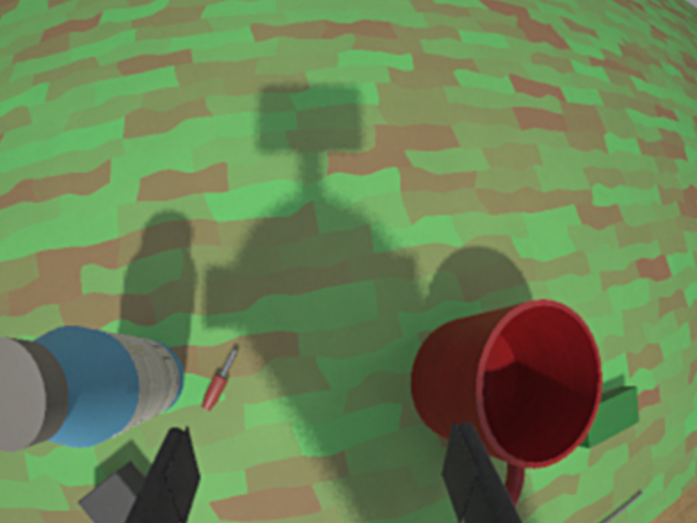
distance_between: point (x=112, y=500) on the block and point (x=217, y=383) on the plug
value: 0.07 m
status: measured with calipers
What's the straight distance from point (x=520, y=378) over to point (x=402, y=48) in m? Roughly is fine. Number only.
0.21
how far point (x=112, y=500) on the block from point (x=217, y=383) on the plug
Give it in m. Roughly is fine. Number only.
0.07
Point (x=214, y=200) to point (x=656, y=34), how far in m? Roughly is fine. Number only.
0.55
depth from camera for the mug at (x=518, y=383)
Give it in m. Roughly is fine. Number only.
0.19
